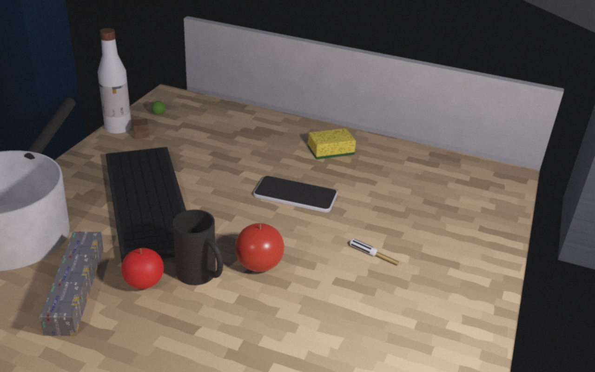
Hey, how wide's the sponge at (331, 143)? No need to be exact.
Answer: 6 centimetres.
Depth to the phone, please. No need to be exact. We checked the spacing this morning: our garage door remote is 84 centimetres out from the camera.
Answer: 130 centimetres.
